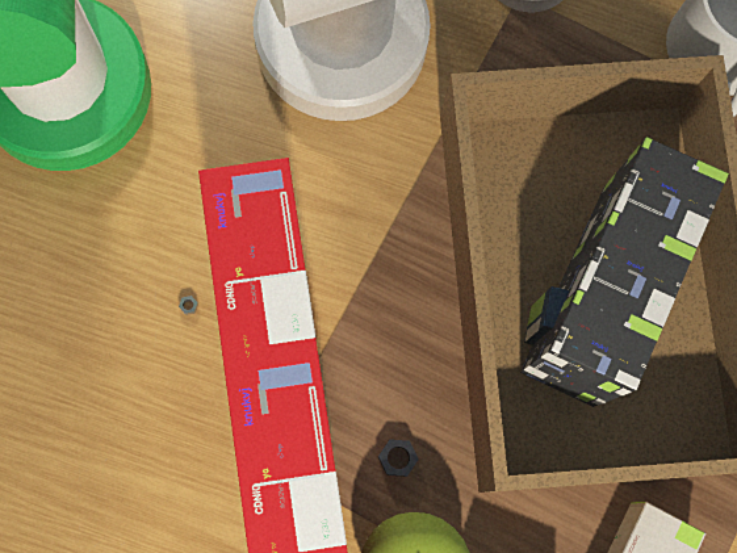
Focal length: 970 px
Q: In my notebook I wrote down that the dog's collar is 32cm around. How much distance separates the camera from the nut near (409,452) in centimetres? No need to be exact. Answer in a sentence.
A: The distance from the camera to the nut near (409,452) is 71cm.
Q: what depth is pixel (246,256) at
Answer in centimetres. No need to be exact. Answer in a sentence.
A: The camera is separated from pixel (246,256) by 56cm.
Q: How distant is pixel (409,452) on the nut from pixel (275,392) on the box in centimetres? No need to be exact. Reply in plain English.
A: Straight-line distance, pixel (275,392) on the box to pixel (409,452) on the nut: 20cm.
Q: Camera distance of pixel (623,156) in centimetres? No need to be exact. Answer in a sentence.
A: The distance from the camera to pixel (623,156) is 79cm.
